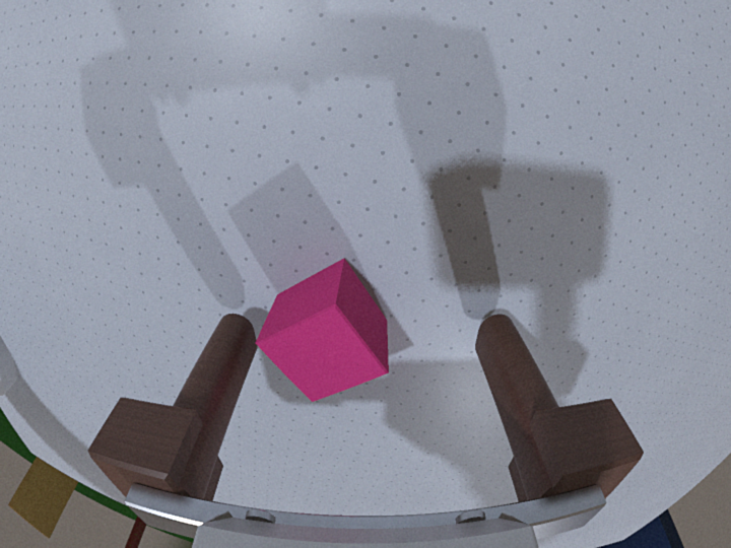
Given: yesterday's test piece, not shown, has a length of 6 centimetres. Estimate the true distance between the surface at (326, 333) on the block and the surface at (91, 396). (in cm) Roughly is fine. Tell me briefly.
I'd say 18 centimetres.

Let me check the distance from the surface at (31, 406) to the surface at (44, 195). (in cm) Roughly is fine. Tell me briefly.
It comes to 21 centimetres.

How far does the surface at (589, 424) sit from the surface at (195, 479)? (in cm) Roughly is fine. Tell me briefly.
Close to 9 centimetres.

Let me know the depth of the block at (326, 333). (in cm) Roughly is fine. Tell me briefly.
The block at (326, 333) sits about 9 centimetres away.

